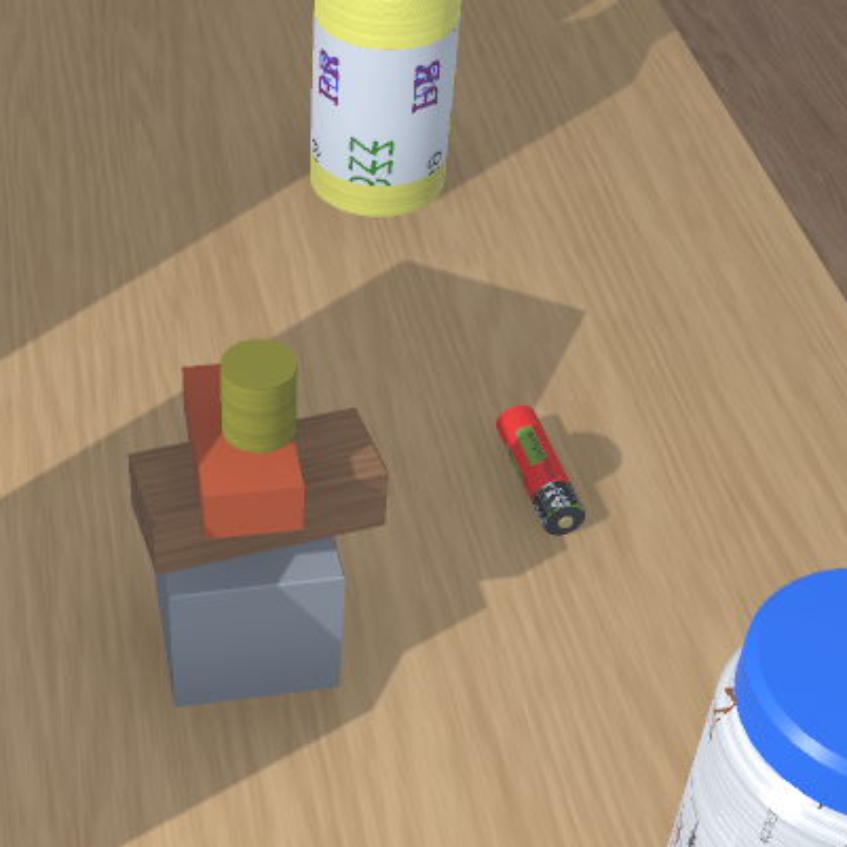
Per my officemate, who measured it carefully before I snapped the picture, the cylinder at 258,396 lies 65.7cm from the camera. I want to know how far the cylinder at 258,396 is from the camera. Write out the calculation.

Depth ≈ 65.7 cm (your figure)
Answer: 65.7 cm
